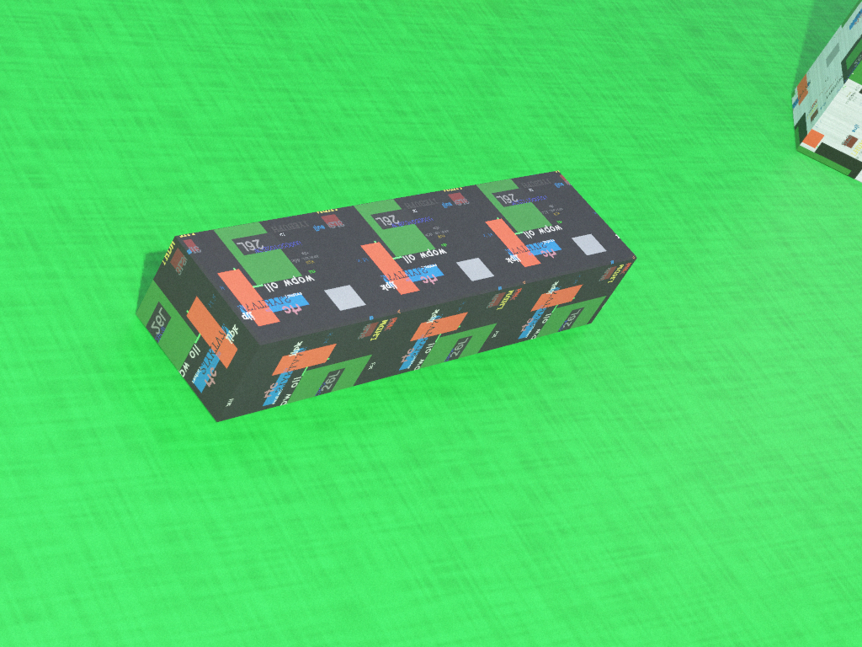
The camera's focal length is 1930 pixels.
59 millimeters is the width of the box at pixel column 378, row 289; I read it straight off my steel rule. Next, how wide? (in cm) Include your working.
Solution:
Physical size = 5.9 cm (given)
There's nothing to calculate: the width is 5.9 cm.
